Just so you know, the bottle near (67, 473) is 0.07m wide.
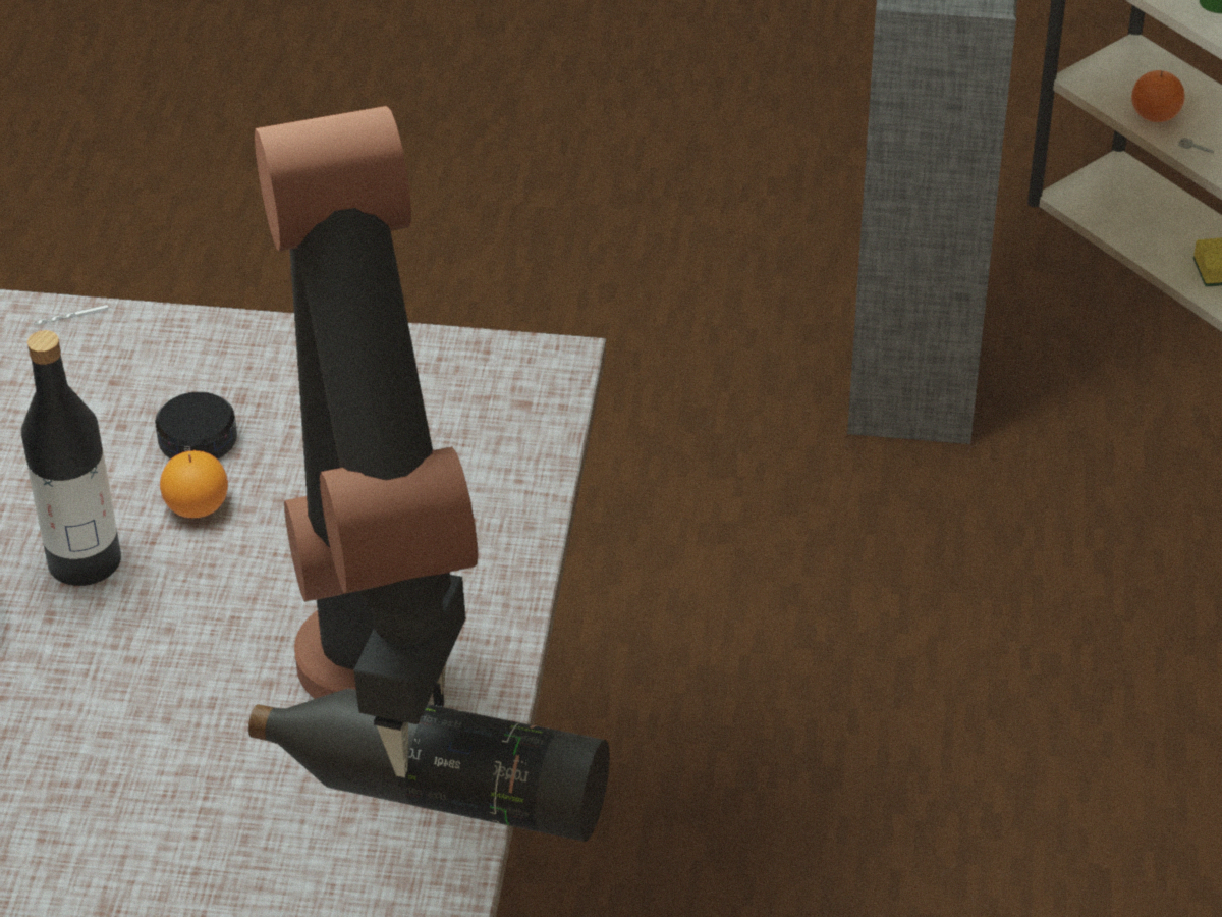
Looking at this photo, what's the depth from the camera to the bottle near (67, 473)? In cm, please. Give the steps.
True span ≈ 7.0 cm (given)
Edges: (27, 465), (101, 450)
Span in pixels = √((101 - 27)² + (465 - 450)²) = 76 px
Focal length ≈ 2920 px
Distance from the camera = focal length · true span / span in pixels = 2920 · 7.0 / 76 = 268.9 cm
